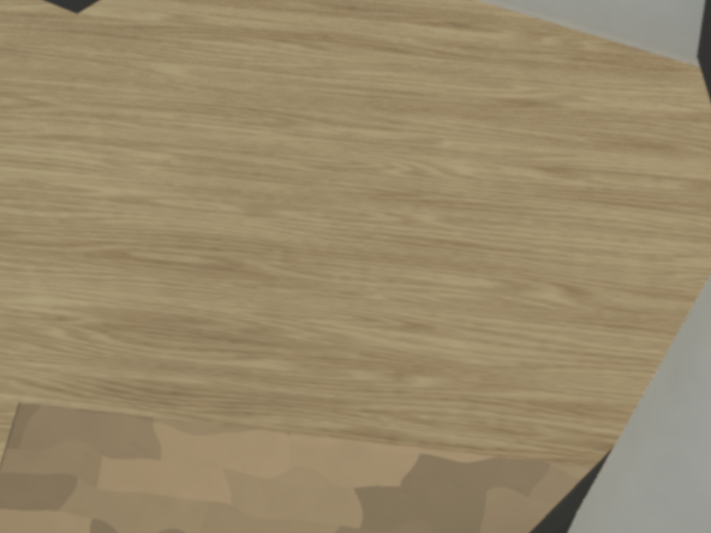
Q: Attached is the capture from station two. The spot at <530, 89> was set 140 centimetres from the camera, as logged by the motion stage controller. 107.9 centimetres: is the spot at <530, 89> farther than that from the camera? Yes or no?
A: Yes.
